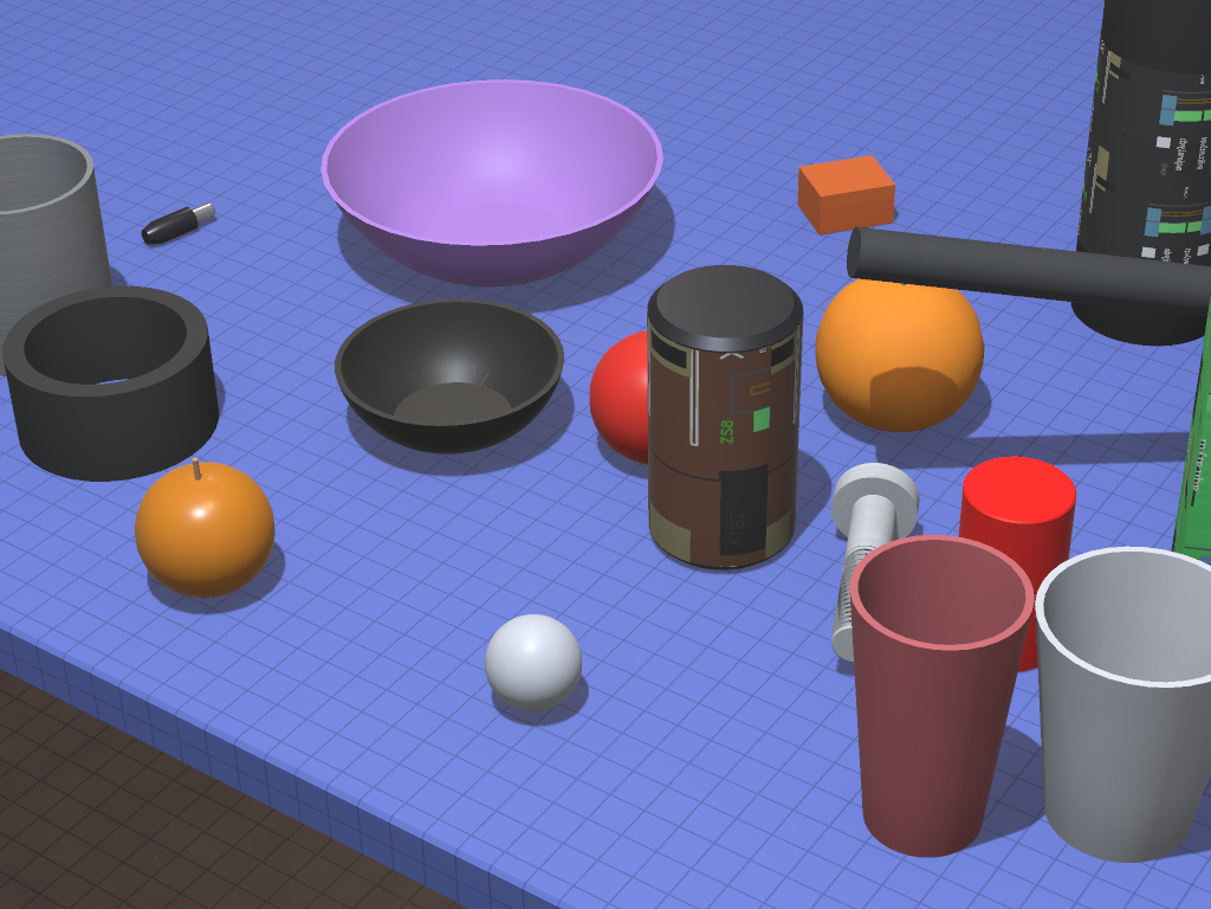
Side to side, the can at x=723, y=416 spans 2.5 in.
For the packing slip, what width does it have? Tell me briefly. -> Measured across, the can at x=723, y=416 comes to 2.5 in.
